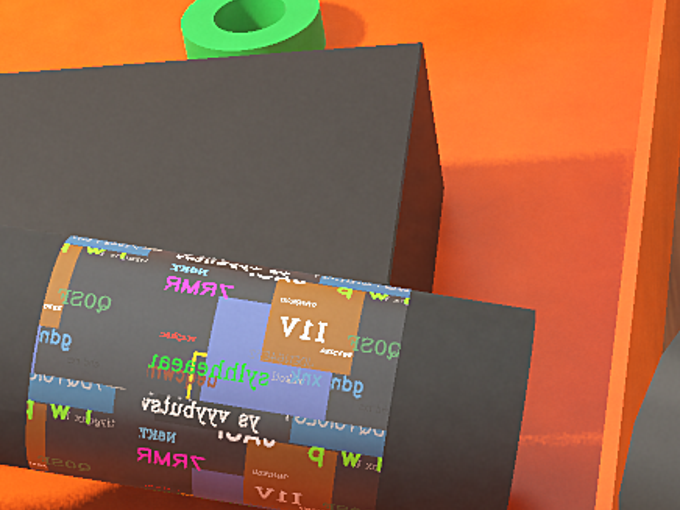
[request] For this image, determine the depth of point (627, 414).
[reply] 737 millimeters
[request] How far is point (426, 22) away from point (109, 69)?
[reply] 183 millimeters
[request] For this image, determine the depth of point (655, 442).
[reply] 499 millimeters
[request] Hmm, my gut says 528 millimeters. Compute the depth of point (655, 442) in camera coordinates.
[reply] 499 millimeters
